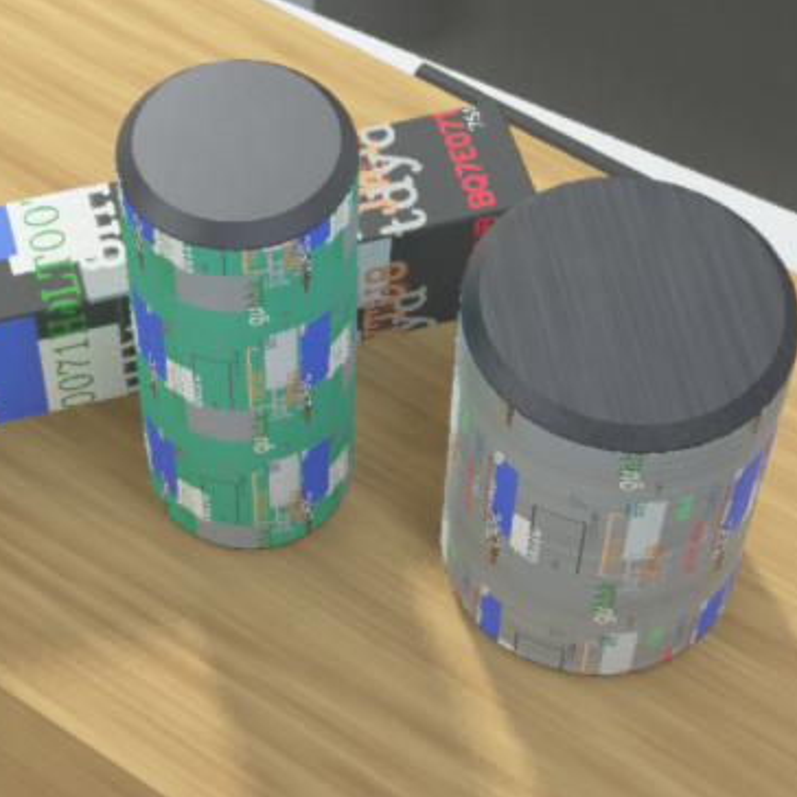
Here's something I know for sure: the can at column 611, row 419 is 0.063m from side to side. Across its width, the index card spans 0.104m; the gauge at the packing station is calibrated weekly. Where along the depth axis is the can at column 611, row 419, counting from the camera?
0.443m
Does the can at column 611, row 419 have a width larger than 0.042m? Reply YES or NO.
YES
